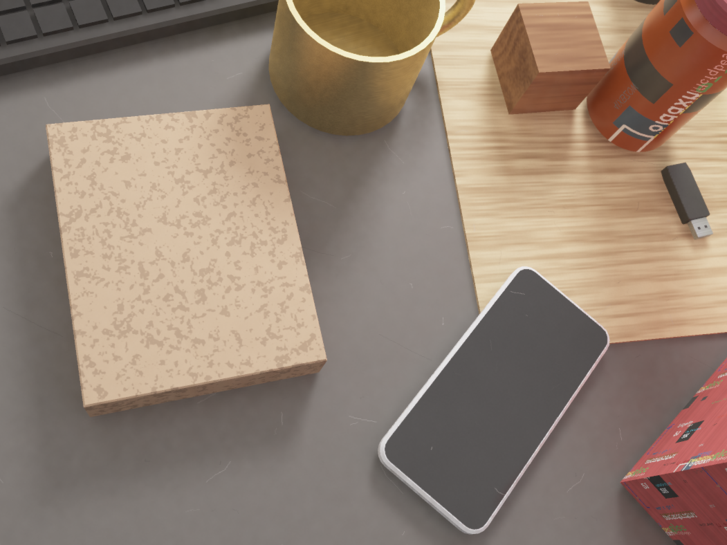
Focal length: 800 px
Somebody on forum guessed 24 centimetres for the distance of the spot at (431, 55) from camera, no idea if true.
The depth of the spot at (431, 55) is 51 centimetres.
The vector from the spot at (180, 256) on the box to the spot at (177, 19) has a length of 15 centimetres.
